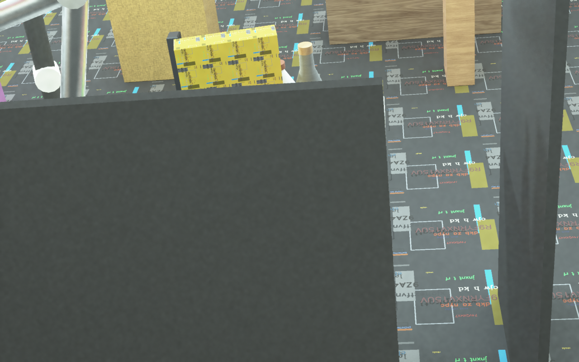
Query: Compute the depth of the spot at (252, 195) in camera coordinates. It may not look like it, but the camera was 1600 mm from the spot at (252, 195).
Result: 1600 mm
